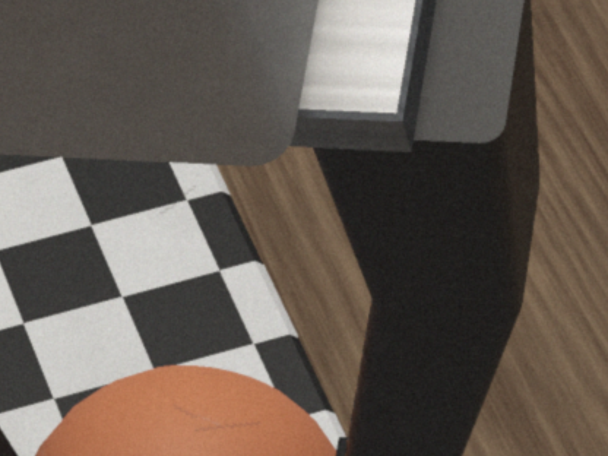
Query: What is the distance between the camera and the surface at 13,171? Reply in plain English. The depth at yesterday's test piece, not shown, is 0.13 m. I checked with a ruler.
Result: Seen from the camera, the surface at 13,171 lies at a depth of 0.65 m.
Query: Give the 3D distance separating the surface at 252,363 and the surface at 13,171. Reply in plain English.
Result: Measured point to point, the surface at 252,363 and the surface at 13,171 are 0.07 m apart.
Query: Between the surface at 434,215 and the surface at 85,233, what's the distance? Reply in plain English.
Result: As the crow flies, the surface at 434,215 to the surface at 85,233 is 0.37 m.
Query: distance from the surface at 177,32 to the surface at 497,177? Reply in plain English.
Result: Measured point to point, the surface at 177,32 and the surface at 497,177 are 0.04 m apart.
